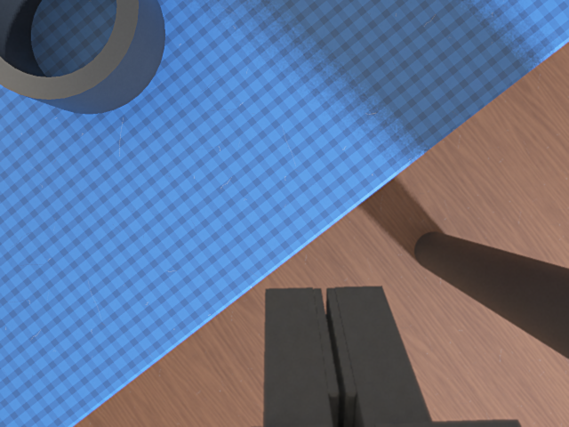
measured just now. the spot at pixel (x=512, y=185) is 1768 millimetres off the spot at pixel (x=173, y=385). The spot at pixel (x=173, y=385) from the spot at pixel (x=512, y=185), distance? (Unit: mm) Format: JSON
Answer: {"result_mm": 1768}
